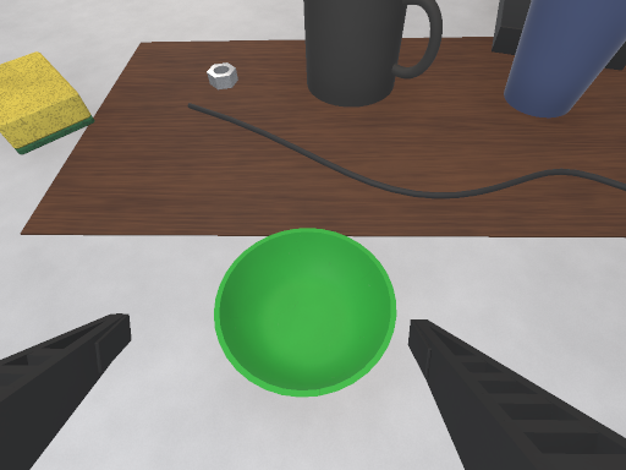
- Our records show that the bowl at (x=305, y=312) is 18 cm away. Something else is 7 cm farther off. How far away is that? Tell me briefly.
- That comes to 25 cm.
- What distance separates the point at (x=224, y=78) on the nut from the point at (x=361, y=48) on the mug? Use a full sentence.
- The Euclidean distance from the point at (x=224, y=78) on the nut to the point at (x=361, y=48) on the mug measures 11.8 cm.
